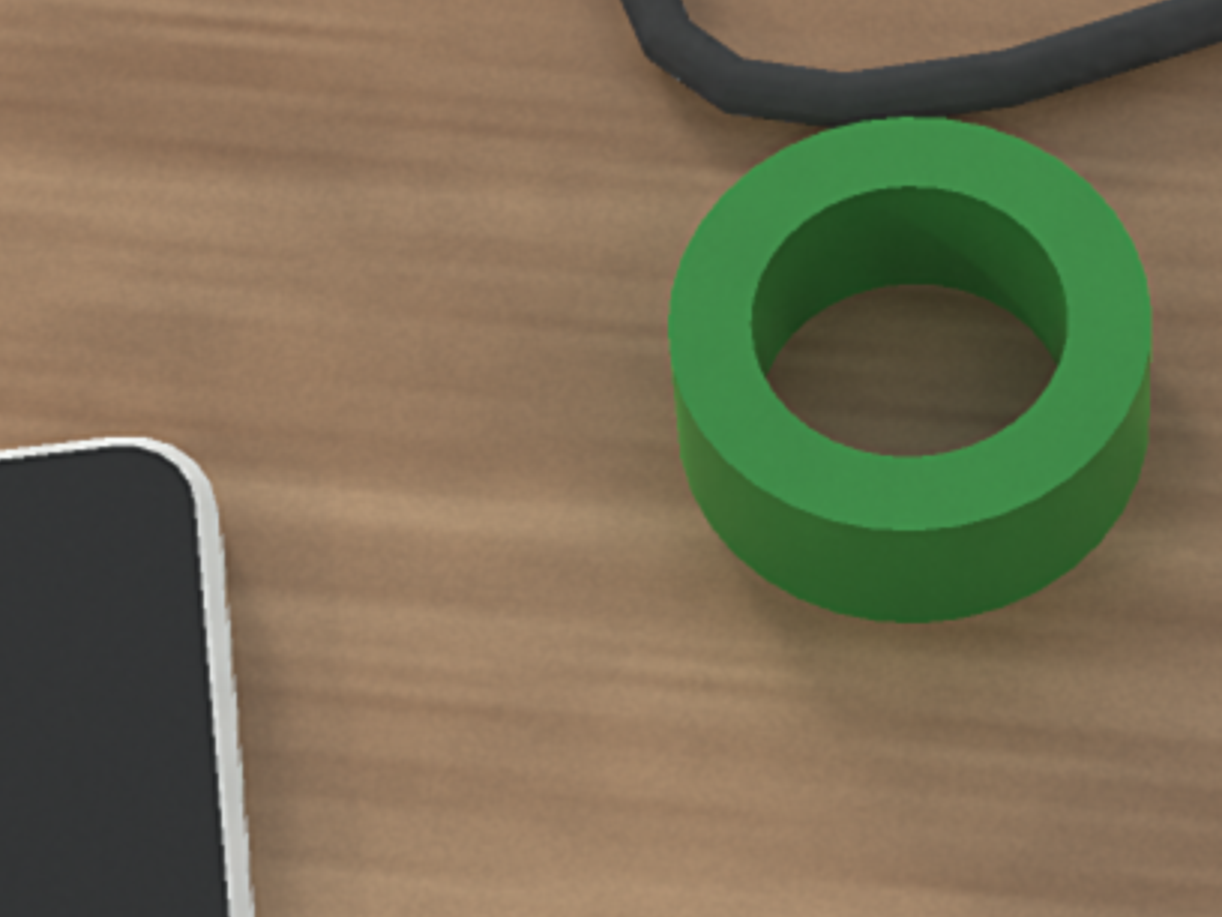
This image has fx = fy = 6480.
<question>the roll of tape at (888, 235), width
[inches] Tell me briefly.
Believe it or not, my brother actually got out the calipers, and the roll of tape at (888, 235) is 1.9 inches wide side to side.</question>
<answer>I'll go with the given 1.9 inches.</answer>
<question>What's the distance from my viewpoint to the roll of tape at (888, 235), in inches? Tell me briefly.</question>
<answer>The camera is 26.6 inches from the roll of tape at (888, 235).</answer>
